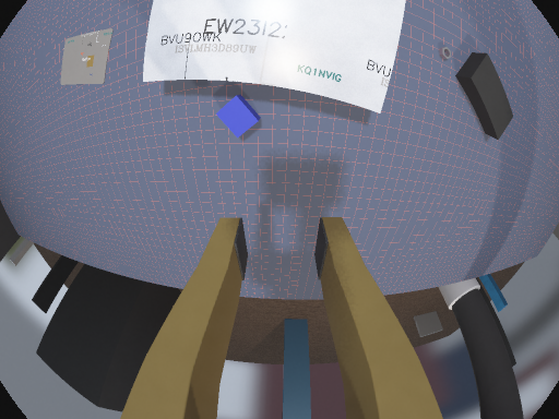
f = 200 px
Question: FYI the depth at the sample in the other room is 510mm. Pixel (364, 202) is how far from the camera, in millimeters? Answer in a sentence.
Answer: The camera is 178mm from pixel (364, 202).

